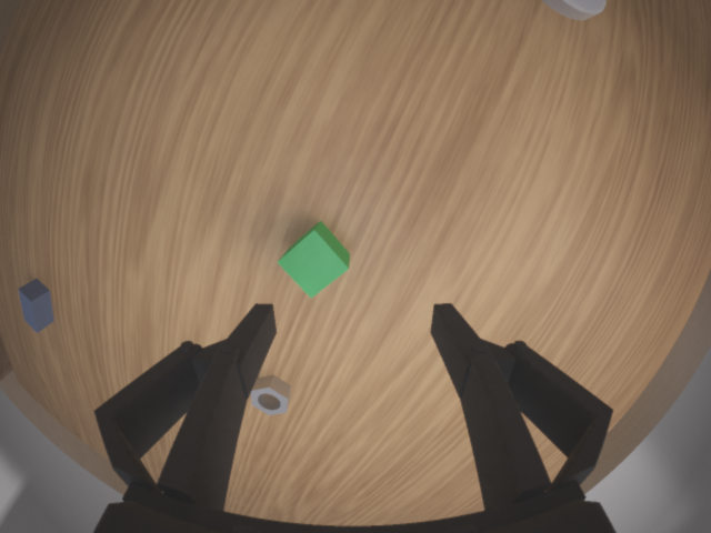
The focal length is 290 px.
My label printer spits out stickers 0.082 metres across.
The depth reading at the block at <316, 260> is 0.164 metres.
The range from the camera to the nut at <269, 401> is 0.233 metres.
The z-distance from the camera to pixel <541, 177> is 0.174 metres.
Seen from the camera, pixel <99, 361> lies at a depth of 0.24 metres.
